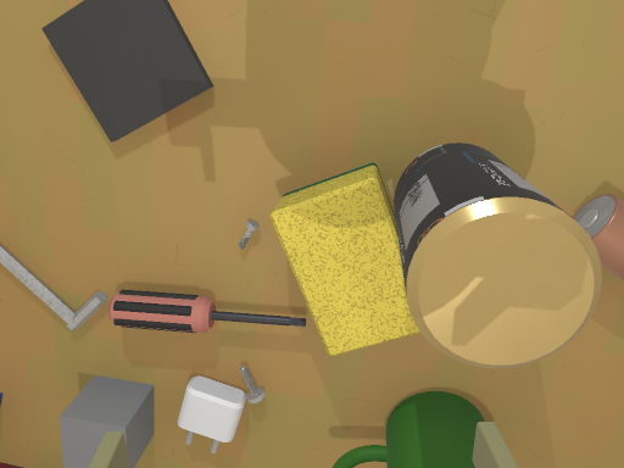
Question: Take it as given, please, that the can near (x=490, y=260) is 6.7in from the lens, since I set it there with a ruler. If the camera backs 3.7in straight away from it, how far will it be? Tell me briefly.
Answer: Going by the figure you gave, it's 10.4in.

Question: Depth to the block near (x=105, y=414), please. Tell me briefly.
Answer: The depth at the block near (x=105, y=414) is 12.8in.

